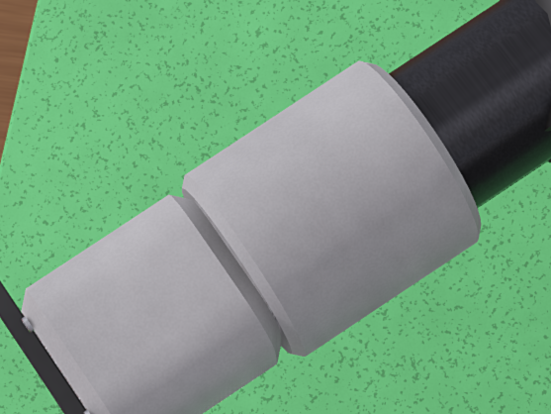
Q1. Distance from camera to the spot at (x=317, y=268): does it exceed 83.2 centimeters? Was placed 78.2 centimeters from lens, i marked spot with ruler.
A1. No

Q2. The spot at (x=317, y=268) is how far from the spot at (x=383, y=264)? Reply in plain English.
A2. Straight line: 2 centimeters.

